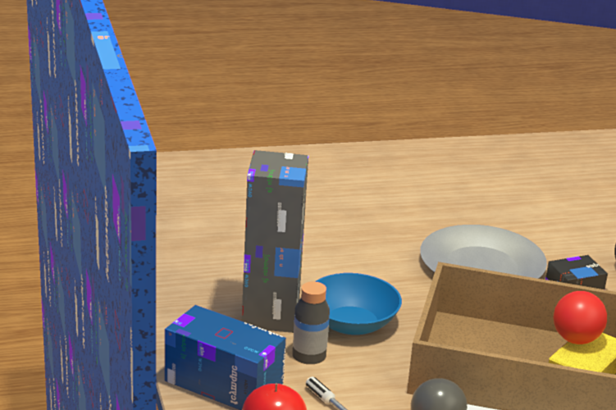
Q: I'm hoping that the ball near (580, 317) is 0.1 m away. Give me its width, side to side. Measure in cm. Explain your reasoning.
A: Distance ≈ 178.2 cm
Opposite edges: (554, 317), (606, 317)
Apparent size = 606 - 554 = 52 px
Focal length ≈ 1450 px
Real size = distance × apparent size / focal length = 178.2 × 52 / 1450 = 6.4 cm
